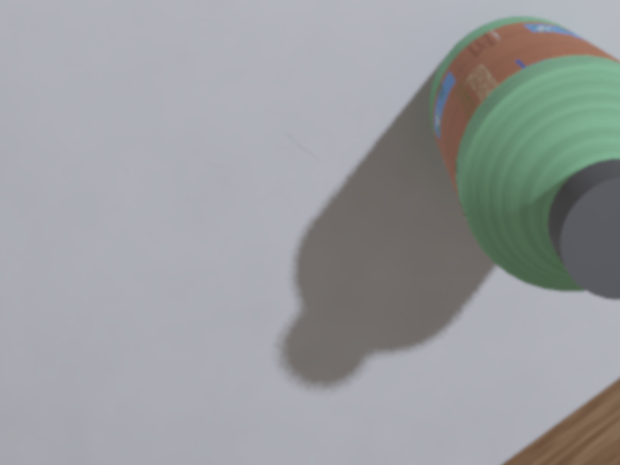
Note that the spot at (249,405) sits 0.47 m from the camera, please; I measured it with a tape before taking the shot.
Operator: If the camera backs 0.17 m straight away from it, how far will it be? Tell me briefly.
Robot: It works out to 0.64 m.
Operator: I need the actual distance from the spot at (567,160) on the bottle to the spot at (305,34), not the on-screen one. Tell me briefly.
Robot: It comes to 0.168 m.
